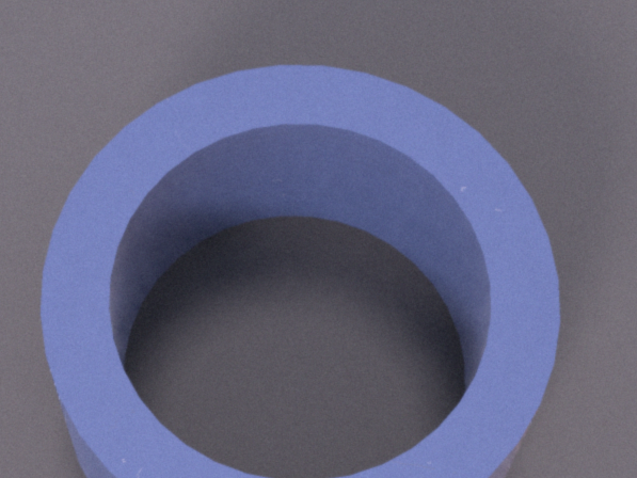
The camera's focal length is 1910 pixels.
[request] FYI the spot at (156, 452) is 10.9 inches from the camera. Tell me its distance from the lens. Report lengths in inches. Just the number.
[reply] 10.9
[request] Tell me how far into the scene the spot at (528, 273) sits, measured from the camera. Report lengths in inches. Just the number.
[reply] 11.4
